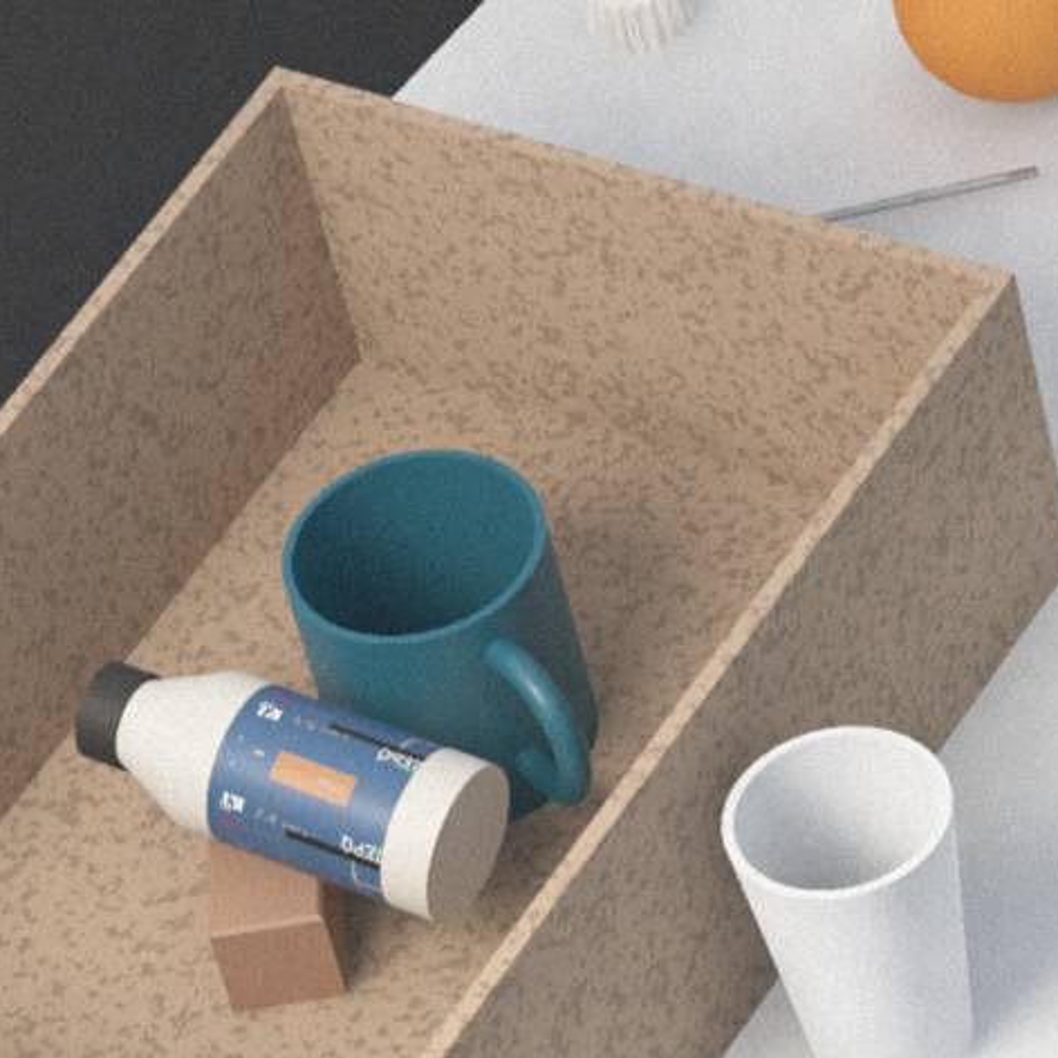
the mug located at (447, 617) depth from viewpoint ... 2.9 m
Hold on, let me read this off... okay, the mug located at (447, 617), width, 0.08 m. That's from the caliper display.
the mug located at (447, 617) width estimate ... 0.08 m
